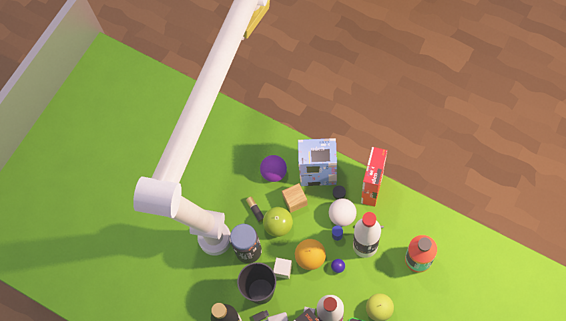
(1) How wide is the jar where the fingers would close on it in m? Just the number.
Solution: 0.06
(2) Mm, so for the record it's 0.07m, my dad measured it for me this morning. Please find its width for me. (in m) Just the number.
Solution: 0.07
